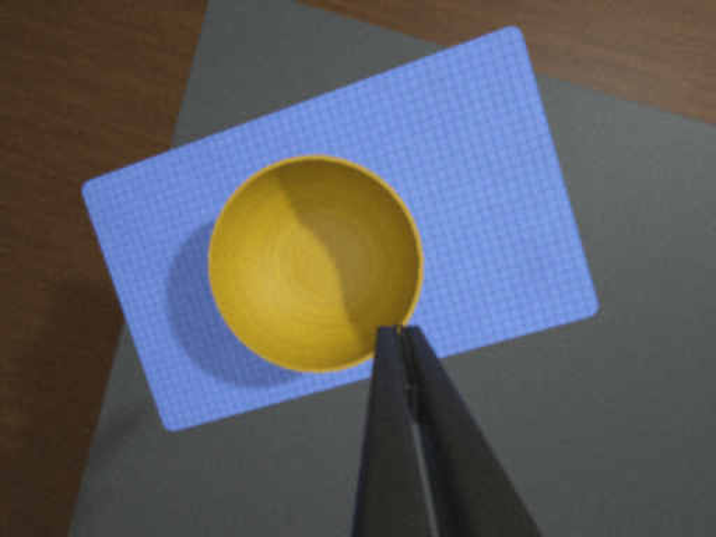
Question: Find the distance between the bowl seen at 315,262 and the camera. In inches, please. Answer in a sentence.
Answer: I'd estimate 10.6 inches.

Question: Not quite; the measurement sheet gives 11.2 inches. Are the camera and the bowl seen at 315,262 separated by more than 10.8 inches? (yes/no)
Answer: Yes.

